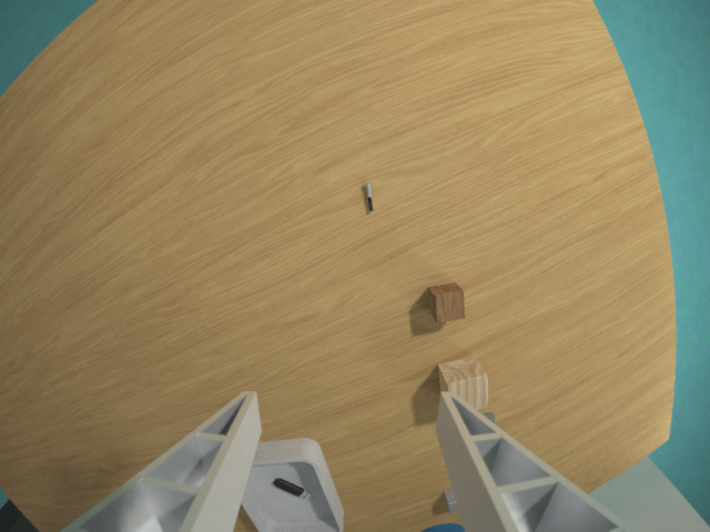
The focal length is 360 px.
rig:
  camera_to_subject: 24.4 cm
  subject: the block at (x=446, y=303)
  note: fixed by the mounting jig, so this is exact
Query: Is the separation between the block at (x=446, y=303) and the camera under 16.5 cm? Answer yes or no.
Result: no
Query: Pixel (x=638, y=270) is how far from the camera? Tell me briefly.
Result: Along the camera's viewing axis, pixel (x=638, y=270) is 26.3 cm out.
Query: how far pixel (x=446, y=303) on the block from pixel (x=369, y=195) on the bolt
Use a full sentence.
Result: The 3D distance between pixel (x=446, y=303) on the block and pixel (x=369, y=195) on the bolt comes to 9.1 cm.
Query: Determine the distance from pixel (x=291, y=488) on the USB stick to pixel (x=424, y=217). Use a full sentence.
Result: The 3D distance between pixel (x=291, y=488) on the USB stick and pixel (x=424, y=217) comes to 27.8 cm.
